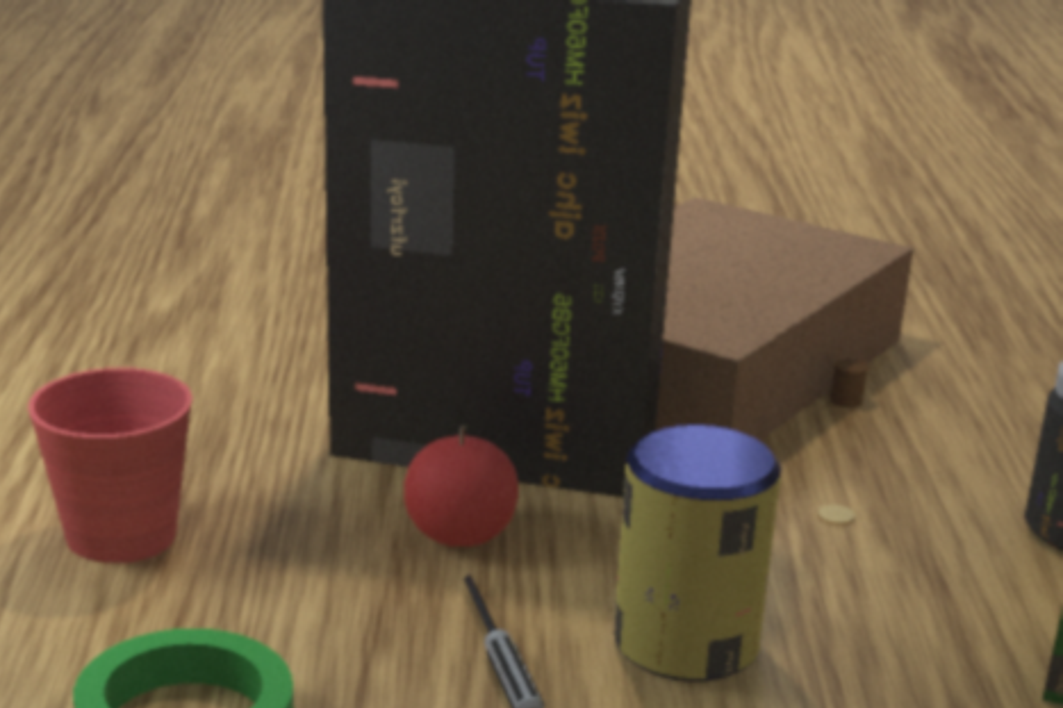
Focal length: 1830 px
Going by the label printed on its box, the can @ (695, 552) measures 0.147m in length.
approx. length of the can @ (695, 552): 0.147m
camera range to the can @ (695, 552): 1.027m
